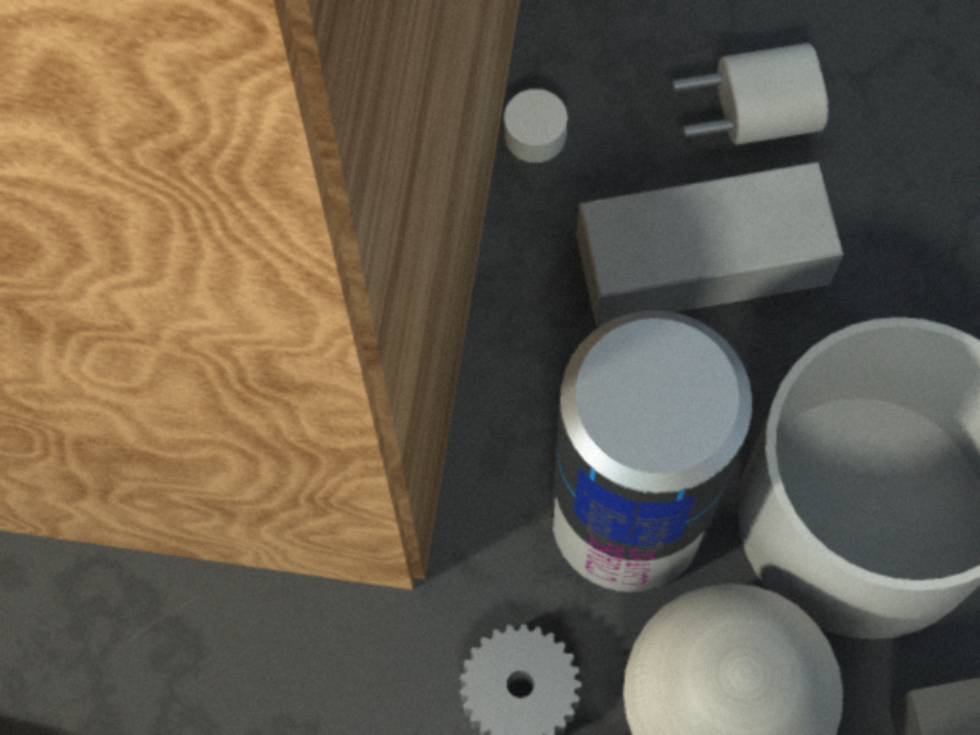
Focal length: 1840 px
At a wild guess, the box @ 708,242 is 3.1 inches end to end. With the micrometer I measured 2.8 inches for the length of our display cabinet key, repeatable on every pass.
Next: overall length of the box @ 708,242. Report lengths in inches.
3.5 inches
